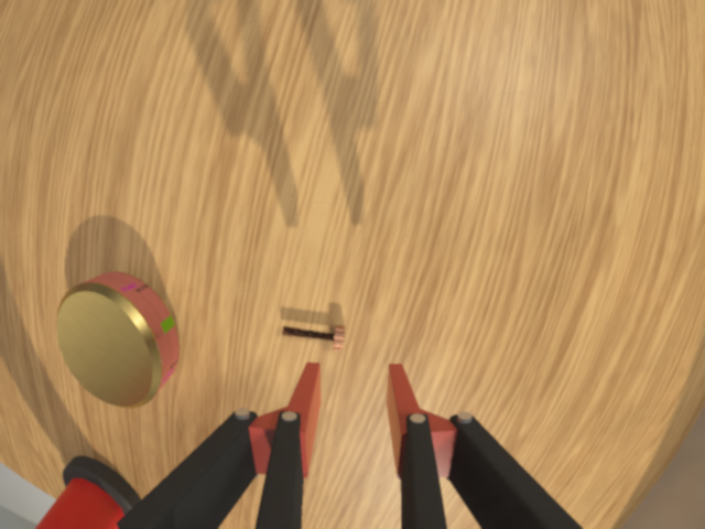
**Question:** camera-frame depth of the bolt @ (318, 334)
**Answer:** roughly 19.6 centimeters

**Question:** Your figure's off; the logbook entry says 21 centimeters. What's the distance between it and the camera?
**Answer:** 21 centimeters

